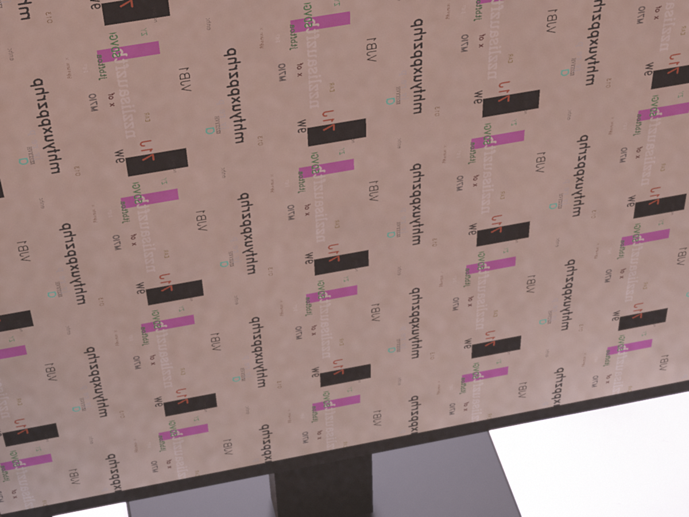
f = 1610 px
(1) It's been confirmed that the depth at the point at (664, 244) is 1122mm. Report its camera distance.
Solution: The answer is 1122mm.
